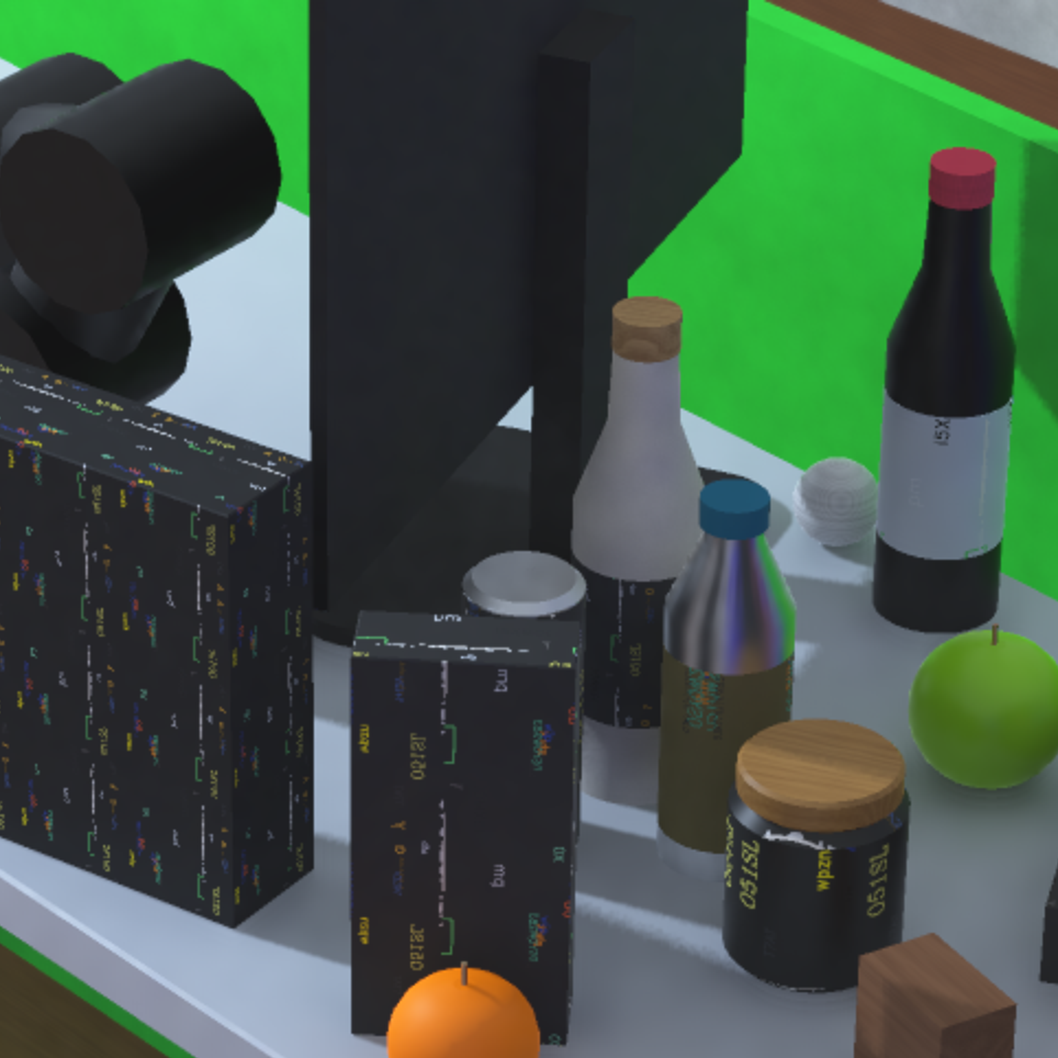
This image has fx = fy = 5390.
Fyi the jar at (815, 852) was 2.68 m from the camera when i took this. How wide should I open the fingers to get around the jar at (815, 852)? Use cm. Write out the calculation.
Depth ≈ 268.0 cm (given)
Edge pixels: (727, 850), (904, 861)
Size in pixels = √((904 − 727)² + (861 − 850)²) = 177 px
Actual size = depth × size in pixels ÷ focal length = 268.0 × 177 ÷ 5390 = 8.8 cm
